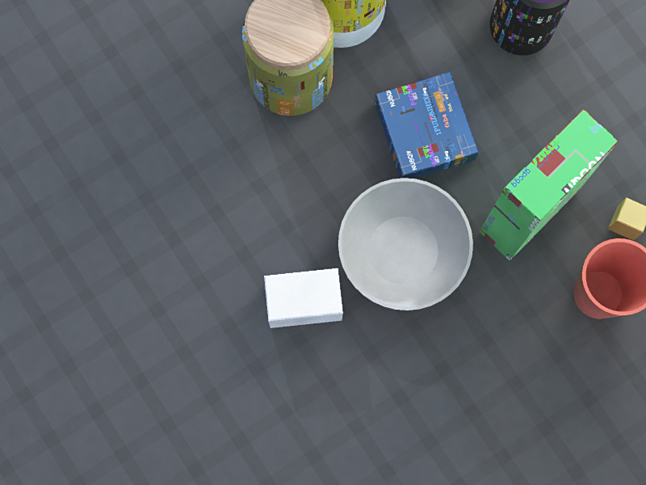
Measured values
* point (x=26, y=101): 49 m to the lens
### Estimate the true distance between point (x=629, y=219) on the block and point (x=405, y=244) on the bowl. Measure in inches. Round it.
About 8 inches apart.

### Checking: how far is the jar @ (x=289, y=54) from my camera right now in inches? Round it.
It's roughly 44 inches from the lens.

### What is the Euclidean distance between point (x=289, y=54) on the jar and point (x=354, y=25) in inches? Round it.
~5 inches

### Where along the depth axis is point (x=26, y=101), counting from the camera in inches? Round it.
It looks closer to 49 inches, so I'd double-check that 49 m.

